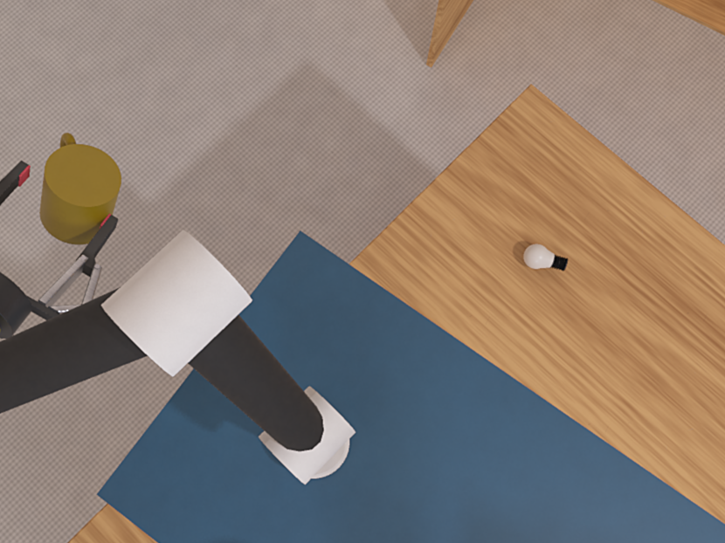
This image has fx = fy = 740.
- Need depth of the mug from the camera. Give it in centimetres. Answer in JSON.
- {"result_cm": 69.3}
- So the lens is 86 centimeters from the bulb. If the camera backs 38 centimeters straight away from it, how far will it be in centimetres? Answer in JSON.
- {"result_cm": 124}
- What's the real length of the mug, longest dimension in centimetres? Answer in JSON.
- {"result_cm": 9.9}
